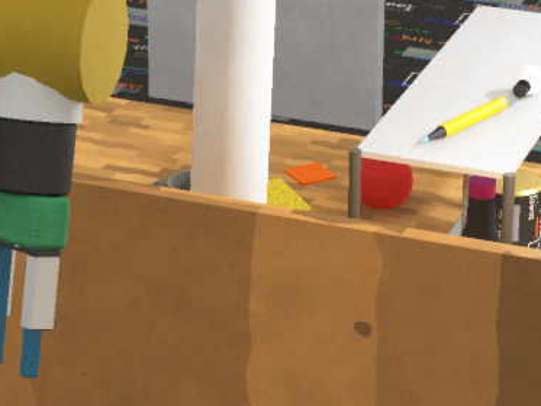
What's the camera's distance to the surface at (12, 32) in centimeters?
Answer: 197 cm.
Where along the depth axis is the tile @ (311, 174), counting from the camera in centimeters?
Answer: 322 cm.
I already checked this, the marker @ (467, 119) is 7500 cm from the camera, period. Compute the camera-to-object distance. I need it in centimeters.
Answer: About 266 cm, going by the photo. Is 7500 cm a typo?
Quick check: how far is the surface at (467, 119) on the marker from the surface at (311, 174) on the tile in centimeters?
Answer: 59 cm.
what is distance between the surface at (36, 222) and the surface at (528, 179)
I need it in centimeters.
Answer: 107 cm.
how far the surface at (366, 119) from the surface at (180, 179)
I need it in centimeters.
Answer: 202 cm.
